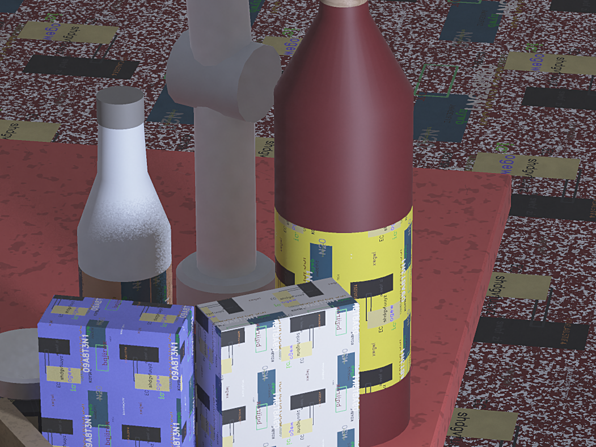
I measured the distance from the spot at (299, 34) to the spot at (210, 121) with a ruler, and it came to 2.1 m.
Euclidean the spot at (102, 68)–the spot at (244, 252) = 2 m
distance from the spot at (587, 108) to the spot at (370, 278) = 2 m
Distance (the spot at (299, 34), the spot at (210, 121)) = 2.1 m
